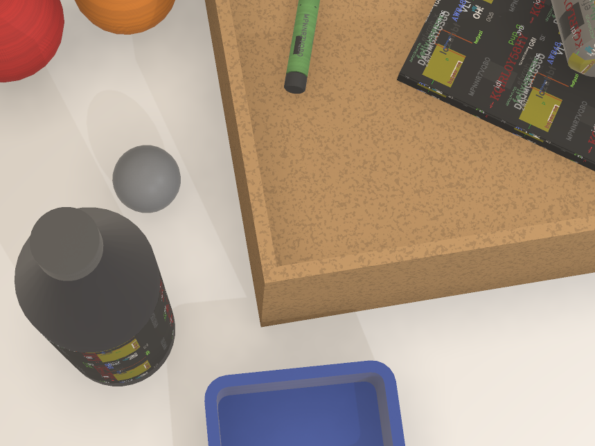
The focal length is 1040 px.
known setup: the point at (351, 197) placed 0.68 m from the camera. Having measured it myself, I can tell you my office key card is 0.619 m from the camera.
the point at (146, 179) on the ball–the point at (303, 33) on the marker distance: 0.152 m.
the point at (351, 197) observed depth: 0.68 m.
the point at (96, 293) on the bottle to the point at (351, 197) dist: 0.246 m.
